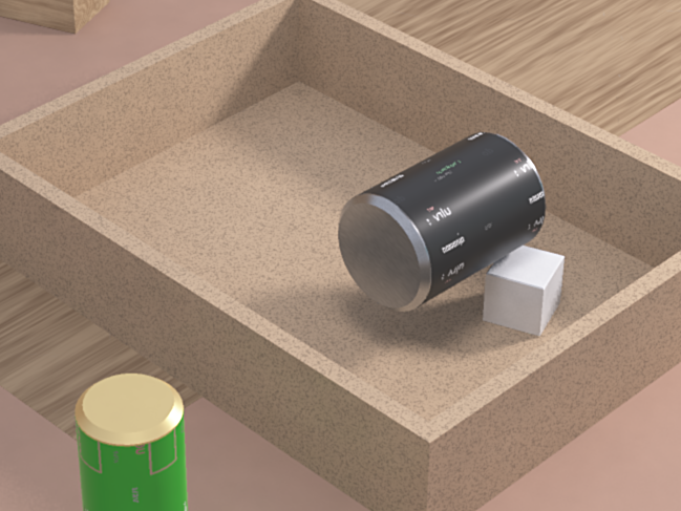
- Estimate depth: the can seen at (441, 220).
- 1.193 m.
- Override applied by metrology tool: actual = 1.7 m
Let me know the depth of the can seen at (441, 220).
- 1.7 m.
